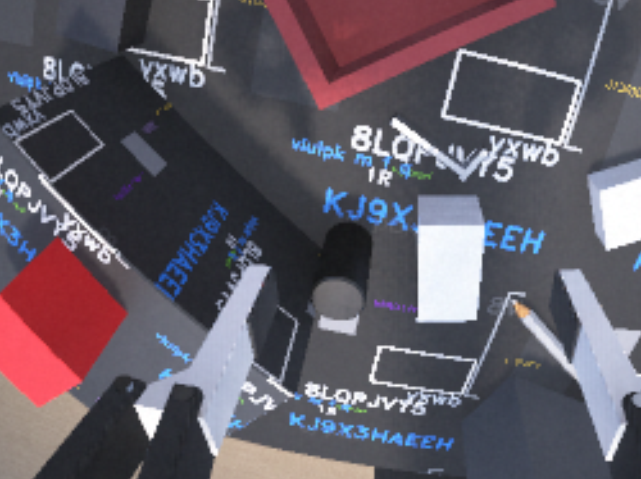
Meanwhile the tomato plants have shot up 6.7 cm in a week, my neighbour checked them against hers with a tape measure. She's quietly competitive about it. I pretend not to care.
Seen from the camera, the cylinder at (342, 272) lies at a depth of 19.2 cm.
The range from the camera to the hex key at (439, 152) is 19.8 cm.
